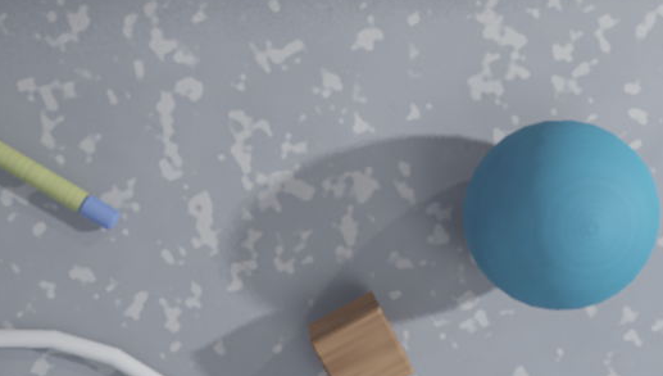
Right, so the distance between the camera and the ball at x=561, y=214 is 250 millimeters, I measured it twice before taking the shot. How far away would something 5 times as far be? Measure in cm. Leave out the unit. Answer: 125
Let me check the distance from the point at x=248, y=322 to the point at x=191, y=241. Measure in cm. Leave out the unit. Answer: 3.9
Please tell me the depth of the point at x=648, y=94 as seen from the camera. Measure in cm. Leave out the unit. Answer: 31.5
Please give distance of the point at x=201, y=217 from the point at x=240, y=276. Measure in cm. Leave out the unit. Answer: 2.8
